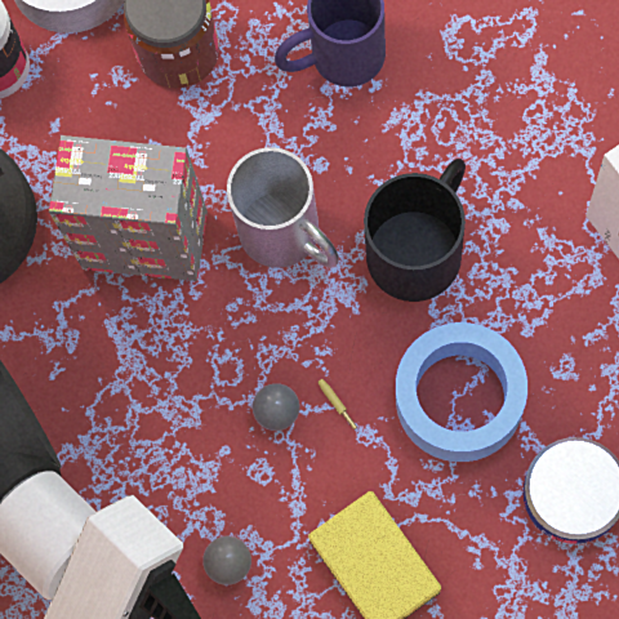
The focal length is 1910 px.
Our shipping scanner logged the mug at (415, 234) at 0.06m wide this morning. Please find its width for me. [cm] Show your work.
Physical span: about 6.0 cm (as stated)
Answer: 6.0 cm
